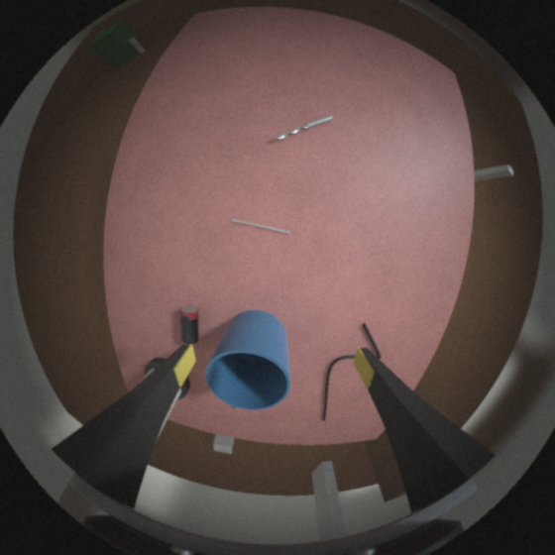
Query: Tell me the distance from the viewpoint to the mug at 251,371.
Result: 10 in
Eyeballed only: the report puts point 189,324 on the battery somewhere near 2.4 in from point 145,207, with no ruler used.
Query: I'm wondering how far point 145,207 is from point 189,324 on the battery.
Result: 7.1 in
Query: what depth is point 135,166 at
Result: 8.3 in
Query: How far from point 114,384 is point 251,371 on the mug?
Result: 93 in
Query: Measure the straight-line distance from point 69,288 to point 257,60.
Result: 90.9 in
